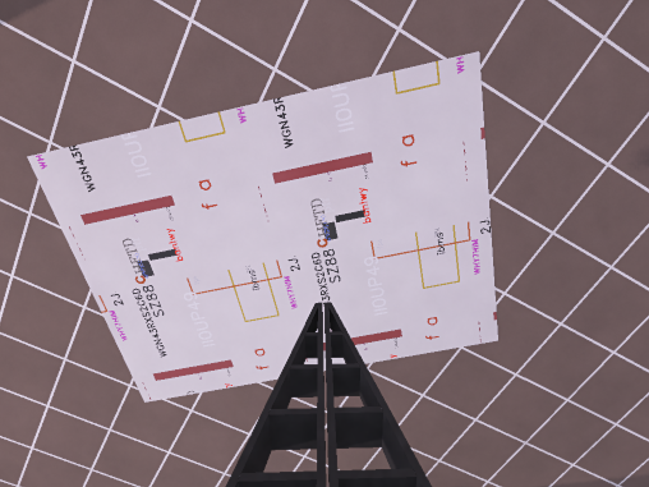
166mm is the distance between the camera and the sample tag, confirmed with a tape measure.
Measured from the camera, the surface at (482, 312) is 289mm away.
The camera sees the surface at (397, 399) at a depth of 319mm.
